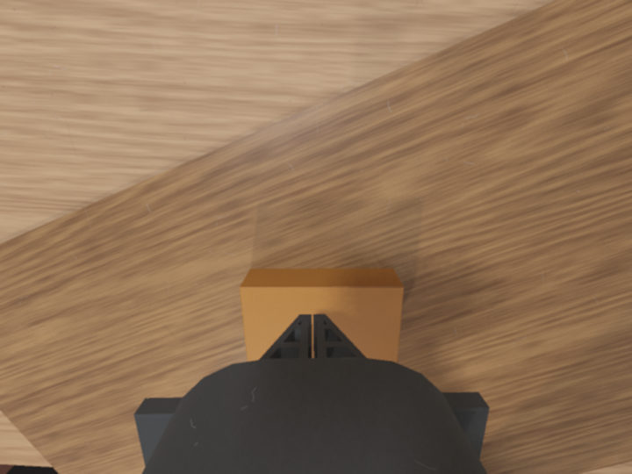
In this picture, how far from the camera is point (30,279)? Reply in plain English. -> The range from the camera to point (30,279) is 7.4 in.
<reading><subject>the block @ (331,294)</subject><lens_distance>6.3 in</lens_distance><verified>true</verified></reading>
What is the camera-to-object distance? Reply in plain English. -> The camera sees the block @ (331,294) at a depth of 6.3 in.
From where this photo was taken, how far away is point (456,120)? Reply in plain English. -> The camera is separated from point (456,120) by 6.2 in.
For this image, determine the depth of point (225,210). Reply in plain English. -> The distance from the camera to point (225,210) is 6.8 in.
